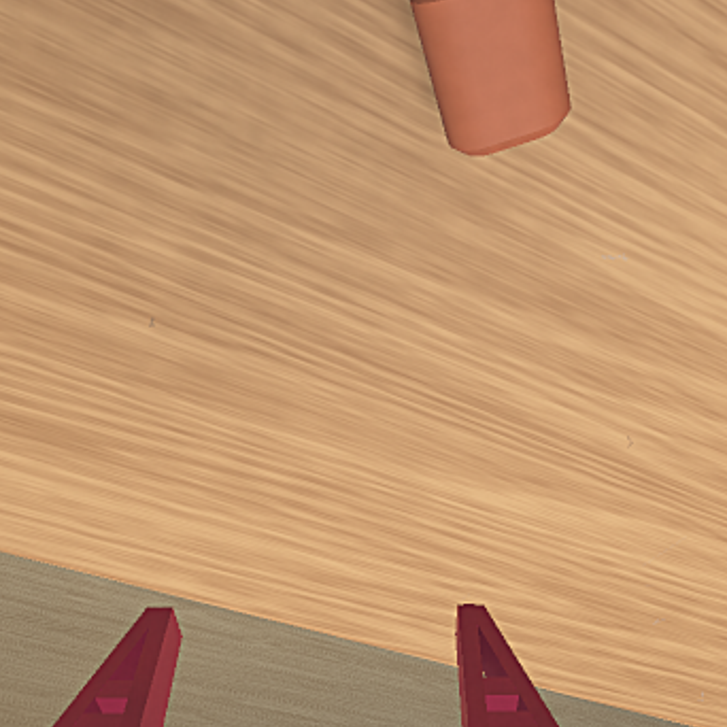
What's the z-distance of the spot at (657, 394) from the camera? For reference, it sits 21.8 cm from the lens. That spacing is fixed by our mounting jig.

21.8 cm

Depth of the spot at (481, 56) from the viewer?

approximately 14.6 cm

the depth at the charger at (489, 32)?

approximately 14.4 cm

